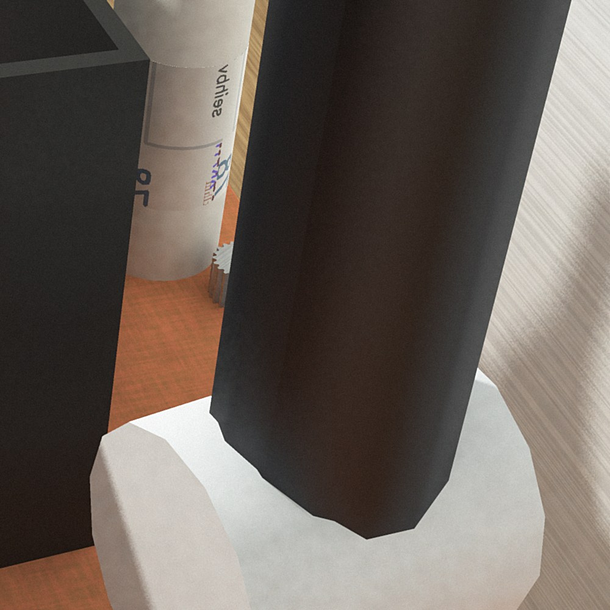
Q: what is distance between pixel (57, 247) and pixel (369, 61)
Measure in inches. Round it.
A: 8 inches
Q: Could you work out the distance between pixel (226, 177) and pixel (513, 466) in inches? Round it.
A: 13 inches
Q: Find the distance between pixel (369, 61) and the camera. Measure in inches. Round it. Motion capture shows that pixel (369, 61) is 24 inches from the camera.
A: 24 inches
